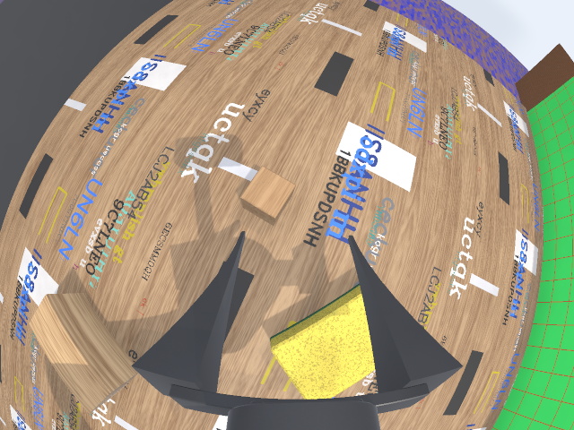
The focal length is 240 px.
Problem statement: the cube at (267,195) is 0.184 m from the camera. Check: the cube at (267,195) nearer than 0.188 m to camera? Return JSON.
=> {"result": true}
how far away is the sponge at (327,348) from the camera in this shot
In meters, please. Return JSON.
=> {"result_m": 0.16}
